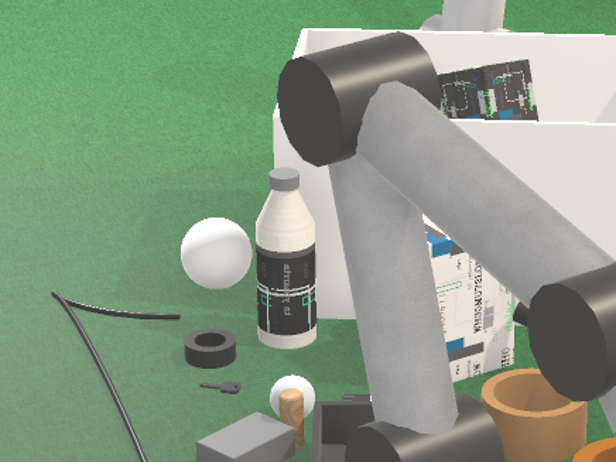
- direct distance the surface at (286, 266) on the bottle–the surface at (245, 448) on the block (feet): 0.9
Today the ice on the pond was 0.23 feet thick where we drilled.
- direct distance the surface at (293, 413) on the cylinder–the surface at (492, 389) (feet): 0.6
